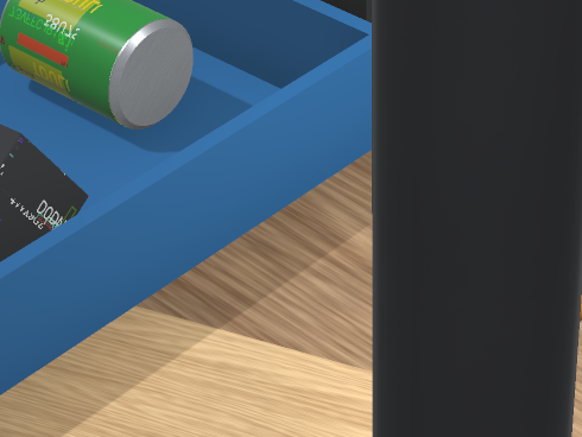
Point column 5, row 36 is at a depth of 5 feet.
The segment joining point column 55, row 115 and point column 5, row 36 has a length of 0.2 feet.
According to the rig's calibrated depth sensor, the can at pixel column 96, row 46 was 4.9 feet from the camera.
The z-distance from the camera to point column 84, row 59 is 4.9 feet.
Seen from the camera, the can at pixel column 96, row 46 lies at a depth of 4.9 feet.
